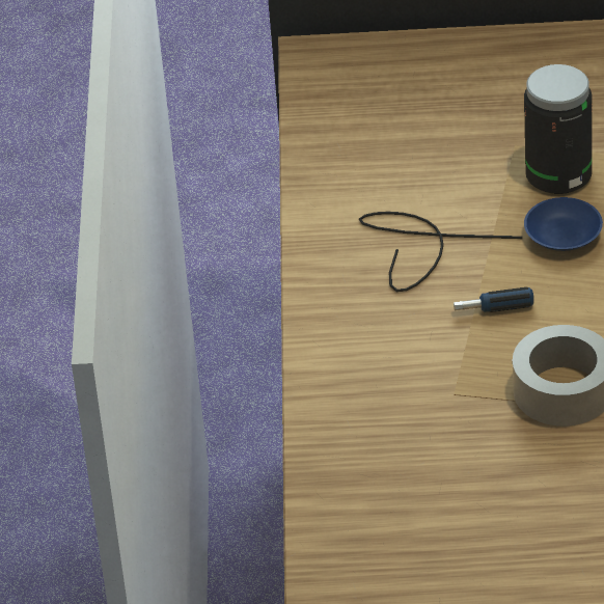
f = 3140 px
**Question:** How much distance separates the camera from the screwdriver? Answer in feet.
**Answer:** The camera is separated from the screwdriver by 11.9 feet.

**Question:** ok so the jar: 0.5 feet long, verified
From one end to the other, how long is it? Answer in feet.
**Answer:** The span of the jar along its longest direction is 0.5 feet.

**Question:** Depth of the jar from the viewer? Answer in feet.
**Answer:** In camera coordinates, the jar has a depth of 11.8 feet.

